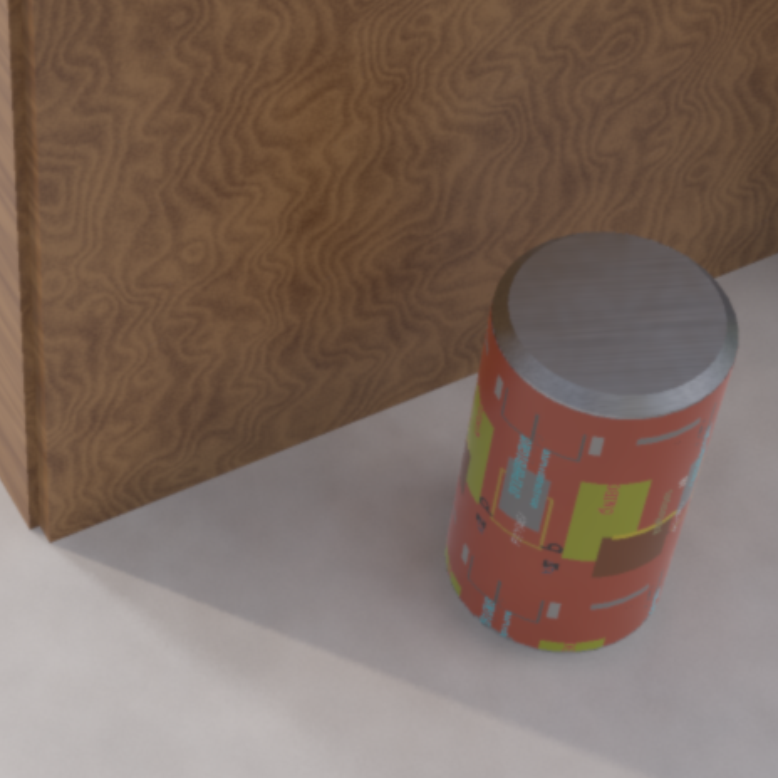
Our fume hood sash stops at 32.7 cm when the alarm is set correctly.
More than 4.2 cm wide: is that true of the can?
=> yes
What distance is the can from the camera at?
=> 64.1 cm
